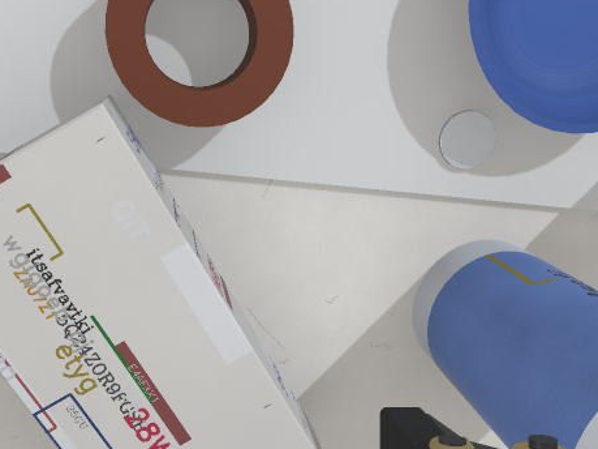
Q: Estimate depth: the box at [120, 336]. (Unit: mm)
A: I'd say 192 millimeters.
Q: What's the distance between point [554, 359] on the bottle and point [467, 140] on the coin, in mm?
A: Estimated: 87 millimeters.
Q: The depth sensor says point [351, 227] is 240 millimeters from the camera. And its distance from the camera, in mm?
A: The camera is 240 millimeters from point [351, 227].
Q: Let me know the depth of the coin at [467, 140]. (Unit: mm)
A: It's 235 millimeters away.
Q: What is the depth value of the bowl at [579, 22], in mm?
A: Depth: 231 millimeters.
